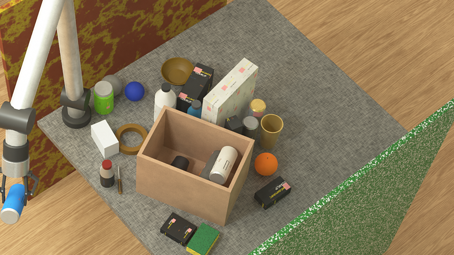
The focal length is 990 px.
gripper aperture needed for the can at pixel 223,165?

The width of the can at pixel 223,165 is 0.05 m.

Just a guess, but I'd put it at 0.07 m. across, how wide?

The true width of the can at pixel 223,165 is 0.05 m.

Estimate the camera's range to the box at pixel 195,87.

The depth of the box at pixel 195,87 is 3.24 m.

